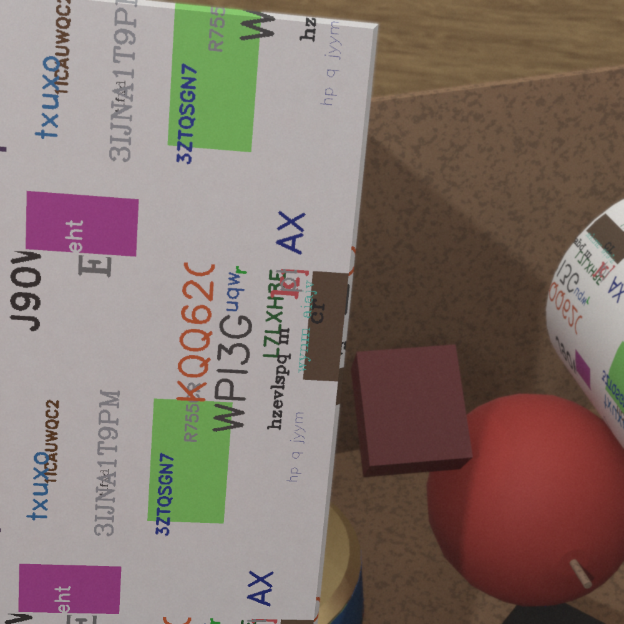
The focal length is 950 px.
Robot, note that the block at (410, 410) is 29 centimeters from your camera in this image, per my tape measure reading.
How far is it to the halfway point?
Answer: 14.5 centimeters
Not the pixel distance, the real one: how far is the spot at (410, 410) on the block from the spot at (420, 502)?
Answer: 13.4 centimeters
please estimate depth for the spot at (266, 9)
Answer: 324.8 centimeters
